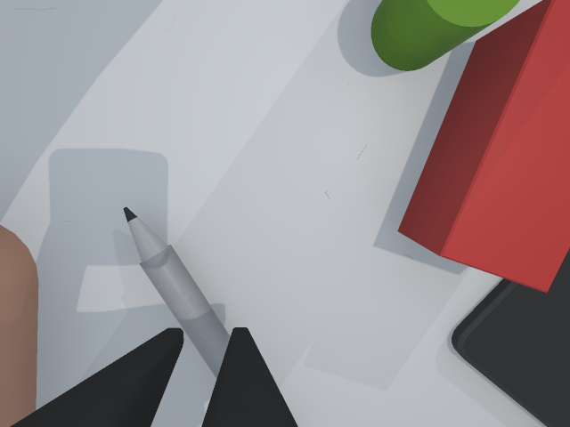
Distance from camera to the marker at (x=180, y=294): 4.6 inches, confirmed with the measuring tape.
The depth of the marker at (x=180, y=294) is 4.6 inches.
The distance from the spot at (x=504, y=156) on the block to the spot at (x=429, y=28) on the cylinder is 1.6 inches.
